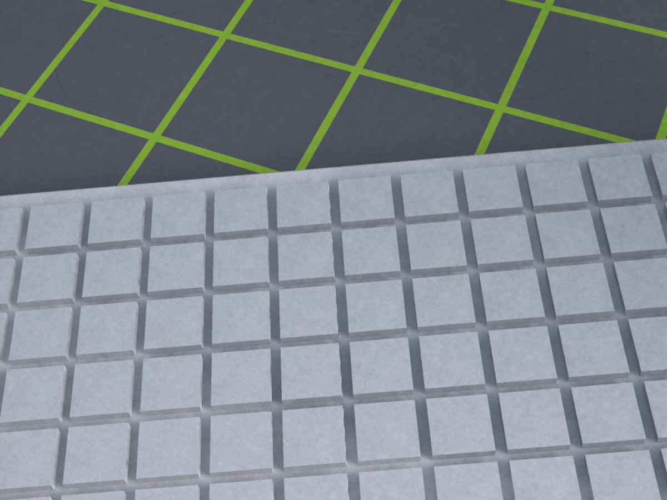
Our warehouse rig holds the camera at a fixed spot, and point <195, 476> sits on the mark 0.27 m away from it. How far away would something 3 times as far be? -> 0.81 m
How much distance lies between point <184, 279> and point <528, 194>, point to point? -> approximately 0.107 m
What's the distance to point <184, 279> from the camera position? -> approximately 0.304 m
